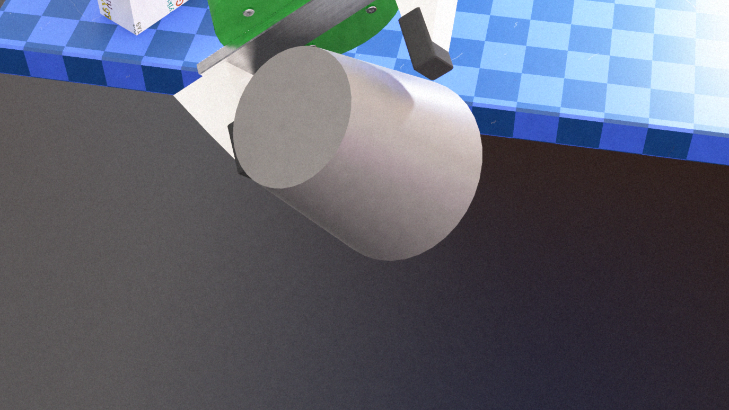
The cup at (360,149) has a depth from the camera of 45 centimeters.
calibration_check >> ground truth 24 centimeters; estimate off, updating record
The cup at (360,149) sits 24 centimeters from the camera.
